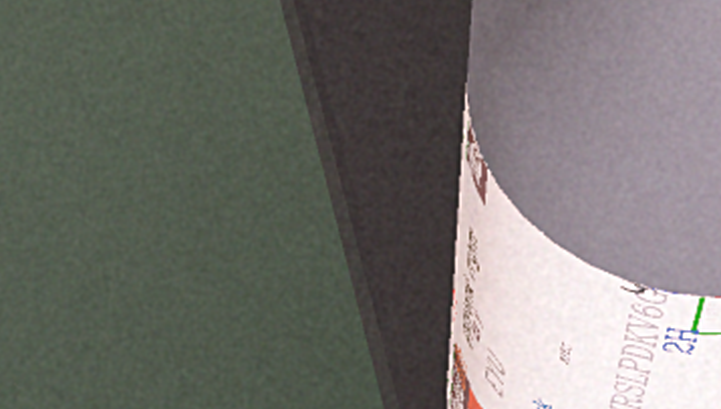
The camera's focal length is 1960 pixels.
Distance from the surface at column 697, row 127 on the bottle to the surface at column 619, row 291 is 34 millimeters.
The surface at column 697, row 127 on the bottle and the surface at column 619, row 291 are 34 millimeters apart.
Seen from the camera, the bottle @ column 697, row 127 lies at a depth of 244 millimeters.
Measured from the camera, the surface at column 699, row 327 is 272 millimeters away.
